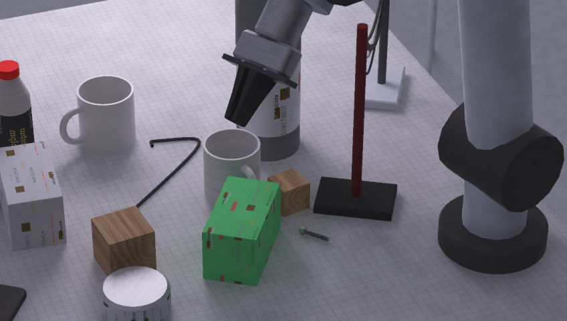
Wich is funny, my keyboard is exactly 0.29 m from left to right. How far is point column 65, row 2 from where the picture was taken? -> Looks like 3.87 m.
